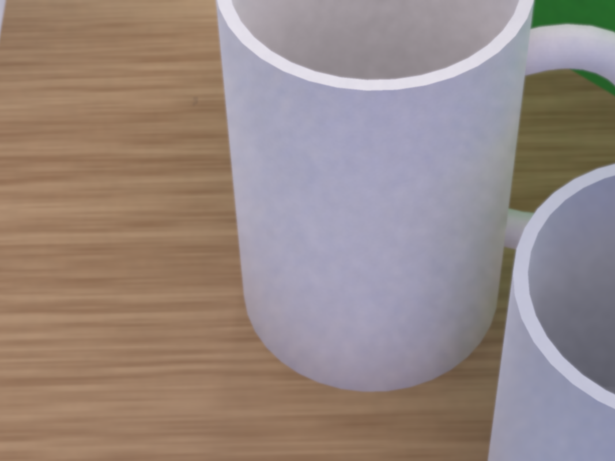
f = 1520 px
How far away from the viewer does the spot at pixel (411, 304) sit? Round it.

Along the camera's viewing axis, the spot at pixel (411, 304) is 37 cm out.

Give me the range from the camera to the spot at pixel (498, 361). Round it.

Along the camera's viewing axis, the spot at pixel (498, 361) is 40 cm out.

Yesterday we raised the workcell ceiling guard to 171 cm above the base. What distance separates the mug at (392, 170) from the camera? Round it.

The mug at (392, 170) is at a depth of 33 cm.

